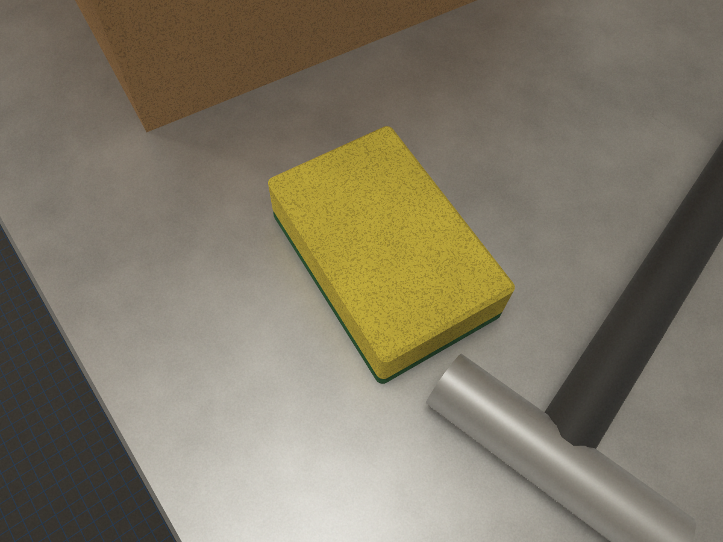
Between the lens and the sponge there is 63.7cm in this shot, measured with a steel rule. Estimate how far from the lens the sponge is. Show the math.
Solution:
Depth = 63.7 cm, as given
No estimate is needed, so the answer is 63.7 cm.
